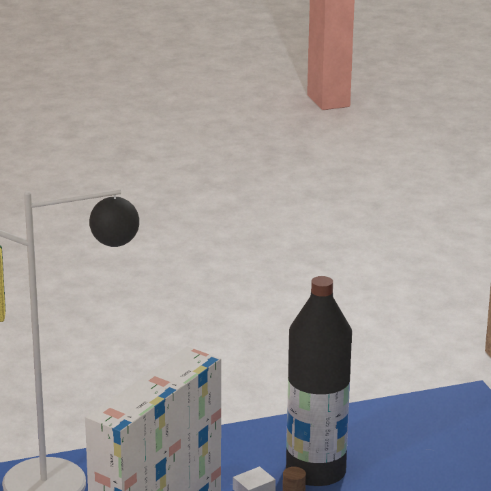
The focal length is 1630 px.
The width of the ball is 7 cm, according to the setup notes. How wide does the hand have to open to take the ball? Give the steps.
Real size = 7.0 cm (given)
No estimate is needed, so the answer is 7.0 cm.
